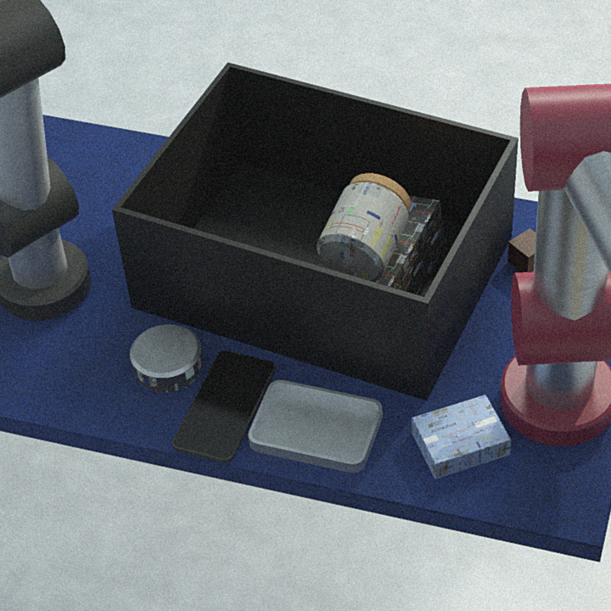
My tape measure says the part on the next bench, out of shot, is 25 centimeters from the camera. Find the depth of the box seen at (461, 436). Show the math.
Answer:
Physical size ≈ 9.7 cm
Edges: (420, 449), (500, 423)
Size in pixels = √((500 - 420)² + (449 - 423)²) = 84 px
Focal length ≈ 1510 px
Depth = focal length · physical size / size in pixels = 1510 · 9.7 / 84 = 174.4 cm
